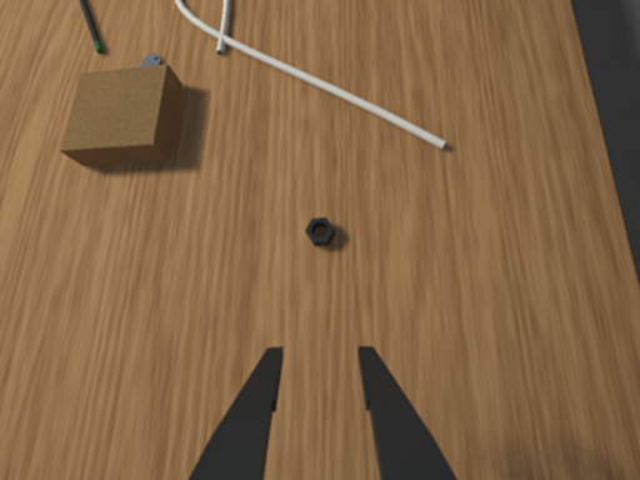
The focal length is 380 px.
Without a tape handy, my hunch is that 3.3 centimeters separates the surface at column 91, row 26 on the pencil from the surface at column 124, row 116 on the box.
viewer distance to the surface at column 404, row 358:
26.1 centimeters.
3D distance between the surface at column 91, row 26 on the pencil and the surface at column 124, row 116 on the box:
15.4 centimeters.
